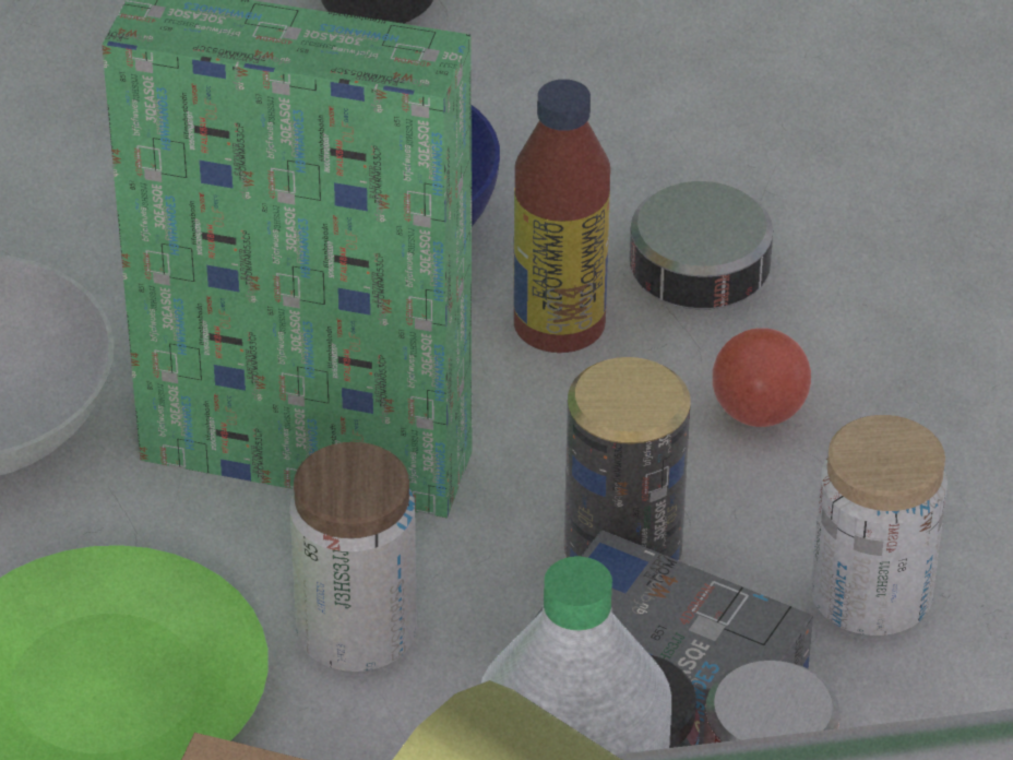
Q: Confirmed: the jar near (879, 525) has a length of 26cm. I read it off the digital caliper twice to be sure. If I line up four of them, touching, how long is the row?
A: Going by the figure you gave, it's 104cm.
